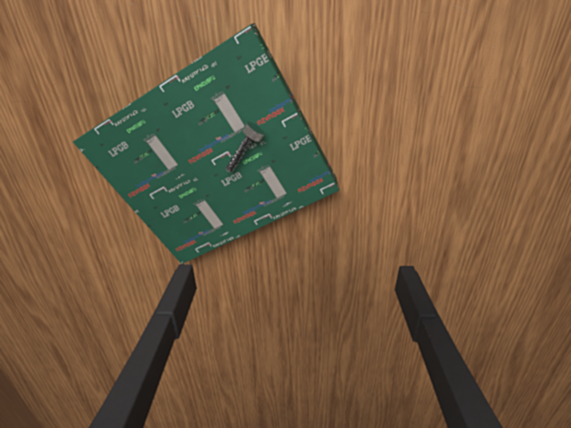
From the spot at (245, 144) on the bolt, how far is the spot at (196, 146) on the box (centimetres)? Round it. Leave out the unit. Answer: 4
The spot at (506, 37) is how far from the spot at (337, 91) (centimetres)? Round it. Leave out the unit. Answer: 11
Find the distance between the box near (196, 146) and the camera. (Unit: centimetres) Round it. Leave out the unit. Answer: 24
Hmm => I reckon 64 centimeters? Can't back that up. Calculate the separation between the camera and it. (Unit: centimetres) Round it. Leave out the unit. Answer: 24
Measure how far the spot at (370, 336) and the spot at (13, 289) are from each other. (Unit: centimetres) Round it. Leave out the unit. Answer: 38
